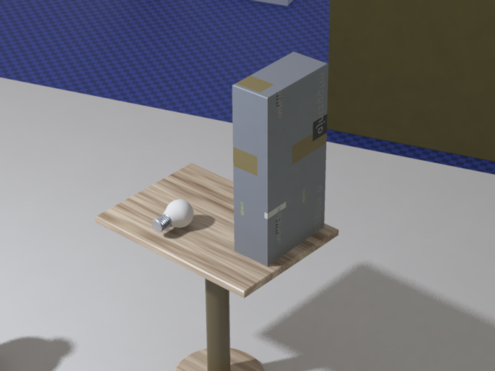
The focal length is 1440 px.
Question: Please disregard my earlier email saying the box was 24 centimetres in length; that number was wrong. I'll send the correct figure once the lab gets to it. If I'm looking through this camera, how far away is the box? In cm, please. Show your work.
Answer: True size ≈ 18.7 cm
Edges: (275, 260), (280, 58)
Size in the image = √((280 − 275)² + (260 − 58)²) = 202 px
Depth = focal length × true size / size in the image = 1440 × 18.7 / 202 = 133.3 cm
